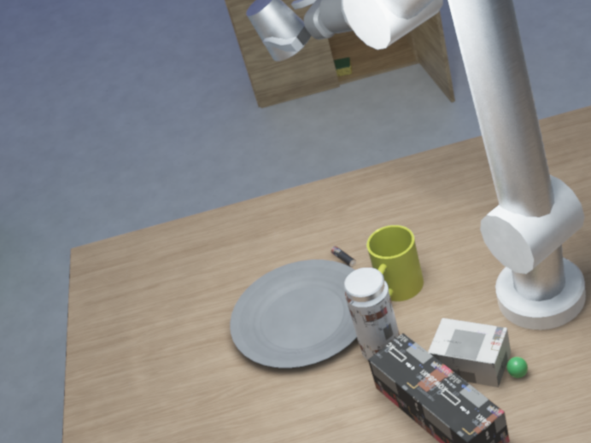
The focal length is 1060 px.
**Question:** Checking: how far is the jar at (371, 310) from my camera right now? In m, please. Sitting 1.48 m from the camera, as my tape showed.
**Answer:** It's 1.48 m.

